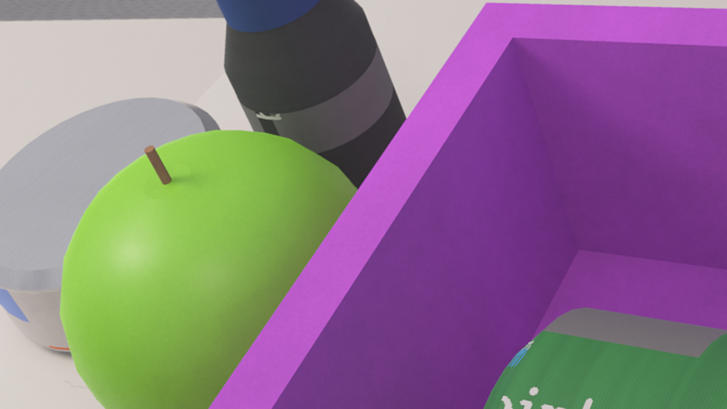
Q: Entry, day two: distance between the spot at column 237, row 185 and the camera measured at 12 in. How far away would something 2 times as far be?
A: 24 in.
